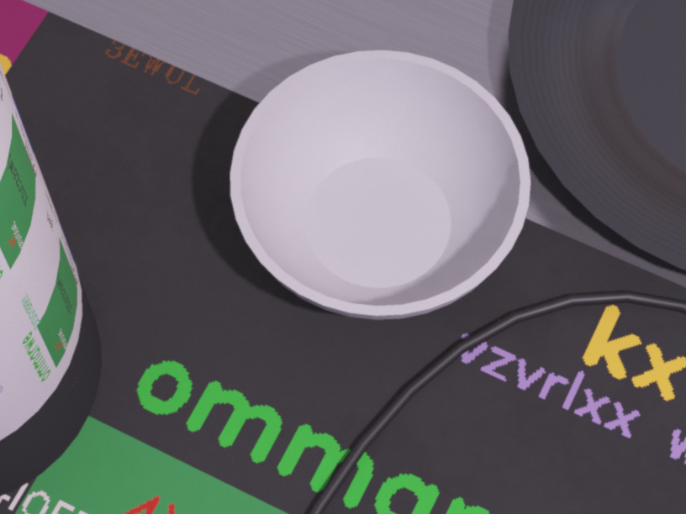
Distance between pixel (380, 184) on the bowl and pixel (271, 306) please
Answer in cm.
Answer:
5.3 centimeters
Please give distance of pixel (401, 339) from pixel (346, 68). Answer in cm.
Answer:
8.6 centimeters
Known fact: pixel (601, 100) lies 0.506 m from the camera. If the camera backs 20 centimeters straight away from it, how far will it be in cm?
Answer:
70.6 centimeters
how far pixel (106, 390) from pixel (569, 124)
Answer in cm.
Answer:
16.7 centimeters
